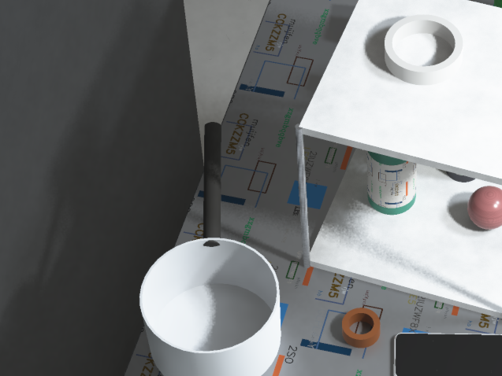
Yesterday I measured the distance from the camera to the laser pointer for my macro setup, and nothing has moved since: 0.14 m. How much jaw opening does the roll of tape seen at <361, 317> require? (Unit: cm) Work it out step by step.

Depth ≈ 228.5 cm
Endpoints: (342, 328), (379, 328)
Apparent span = 379 - 342 = 37 px
Focal length ≈ 1840 px
Physical span = depth * apparent span / focal length = 228.5 * 37 / 1840 = 4.6 cm
